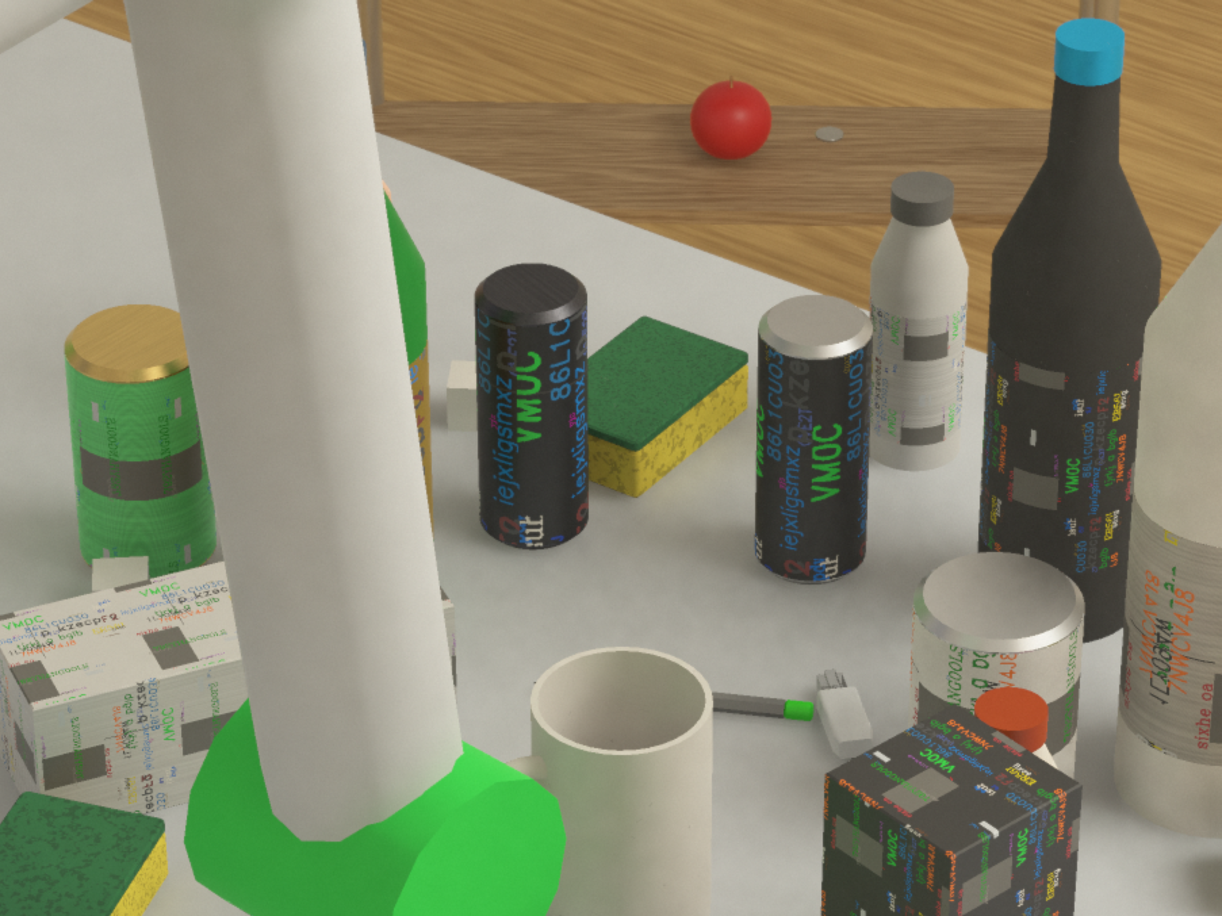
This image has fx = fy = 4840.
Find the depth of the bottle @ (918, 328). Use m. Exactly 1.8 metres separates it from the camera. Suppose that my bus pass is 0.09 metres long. 1.8
